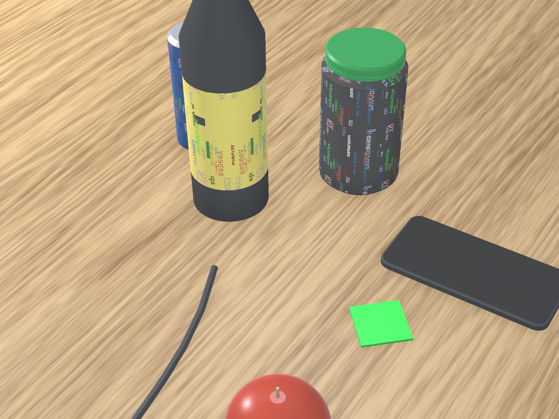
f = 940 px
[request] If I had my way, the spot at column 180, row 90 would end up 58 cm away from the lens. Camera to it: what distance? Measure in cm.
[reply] 95 cm
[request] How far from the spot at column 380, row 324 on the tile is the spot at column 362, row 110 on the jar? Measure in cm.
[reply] 20 cm
